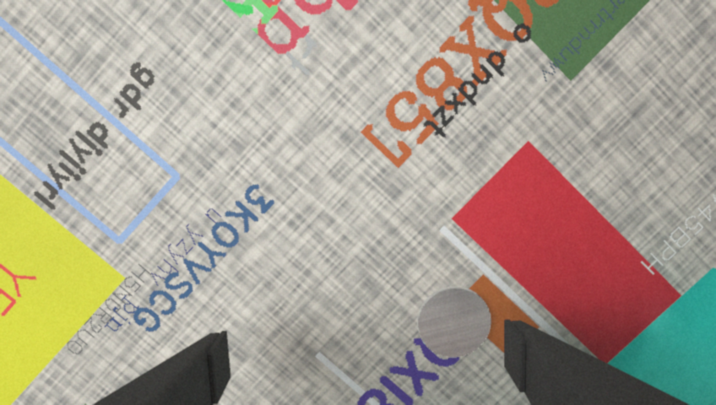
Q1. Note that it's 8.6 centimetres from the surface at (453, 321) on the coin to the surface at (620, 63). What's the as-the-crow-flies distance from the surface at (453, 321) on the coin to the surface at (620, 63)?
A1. 8.6 centimetres

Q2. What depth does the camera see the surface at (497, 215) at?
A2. 14 centimetres

